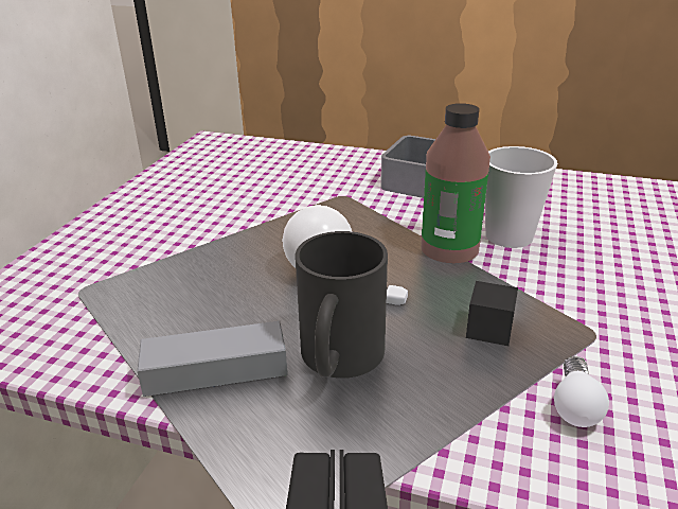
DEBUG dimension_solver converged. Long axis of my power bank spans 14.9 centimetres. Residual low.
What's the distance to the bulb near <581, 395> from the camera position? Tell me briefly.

Estimated at 41.5 centimetres.

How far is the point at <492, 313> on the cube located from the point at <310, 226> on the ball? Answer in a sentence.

My estimate is 17.5 centimetres.

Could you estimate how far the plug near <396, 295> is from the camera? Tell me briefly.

Estimated at 55 centimetres.

